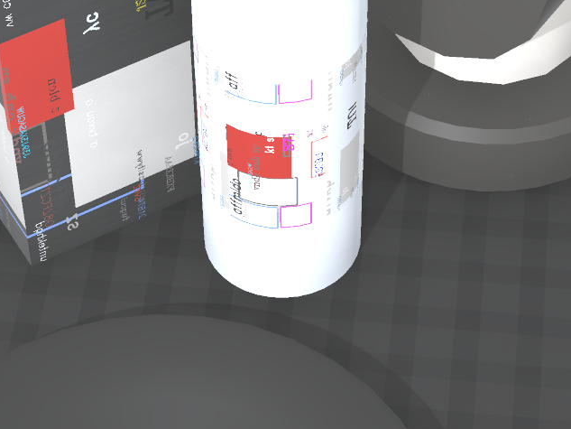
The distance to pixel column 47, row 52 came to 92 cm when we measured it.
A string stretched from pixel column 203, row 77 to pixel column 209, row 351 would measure 12 cm.
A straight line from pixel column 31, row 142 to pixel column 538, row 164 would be 24 cm long.
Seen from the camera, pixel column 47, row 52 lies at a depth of 92 cm.
